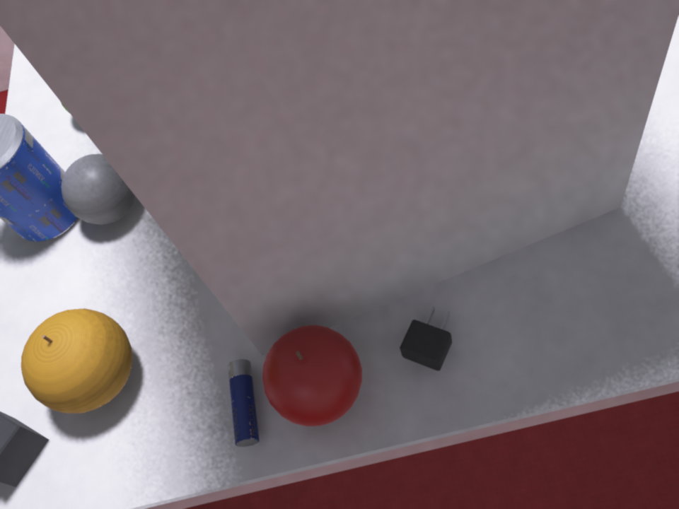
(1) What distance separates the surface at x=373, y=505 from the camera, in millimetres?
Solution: 1272 millimeters
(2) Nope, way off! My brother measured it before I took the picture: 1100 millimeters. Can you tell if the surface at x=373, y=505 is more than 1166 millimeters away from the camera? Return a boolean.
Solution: false
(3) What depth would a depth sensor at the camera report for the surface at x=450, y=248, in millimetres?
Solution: 432 millimeters
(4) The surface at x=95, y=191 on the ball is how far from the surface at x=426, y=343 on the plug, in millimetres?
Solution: 282 millimeters
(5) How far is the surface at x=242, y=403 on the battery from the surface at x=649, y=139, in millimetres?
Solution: 355 millimeters
